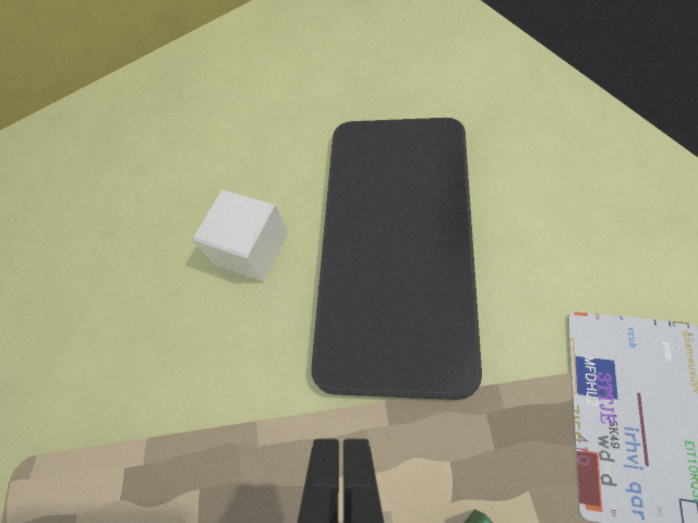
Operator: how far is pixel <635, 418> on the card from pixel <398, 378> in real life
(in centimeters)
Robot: 9.9 centimeters
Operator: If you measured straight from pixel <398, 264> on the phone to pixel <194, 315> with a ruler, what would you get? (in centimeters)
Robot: 11 centimeters
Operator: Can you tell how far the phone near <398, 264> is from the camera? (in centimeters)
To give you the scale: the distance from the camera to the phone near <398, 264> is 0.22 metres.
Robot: 22 centimeters
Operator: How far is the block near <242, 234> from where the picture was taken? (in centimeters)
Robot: 21.3 centimeters
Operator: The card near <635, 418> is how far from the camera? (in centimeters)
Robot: 18.5 centimeters
